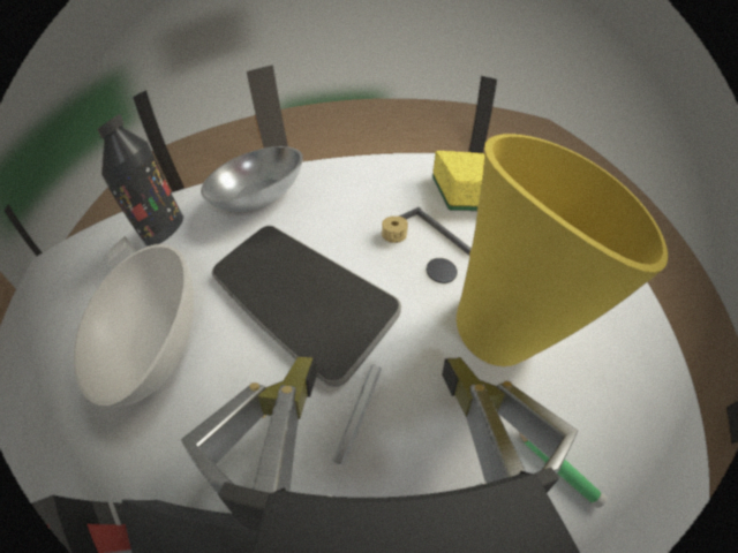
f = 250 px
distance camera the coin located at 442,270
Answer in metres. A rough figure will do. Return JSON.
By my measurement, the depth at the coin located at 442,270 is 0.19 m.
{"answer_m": 0.19}

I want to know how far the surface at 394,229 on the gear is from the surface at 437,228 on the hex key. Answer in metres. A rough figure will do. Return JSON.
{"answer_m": 0.04}

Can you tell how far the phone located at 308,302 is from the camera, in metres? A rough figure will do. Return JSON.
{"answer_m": 0.17}

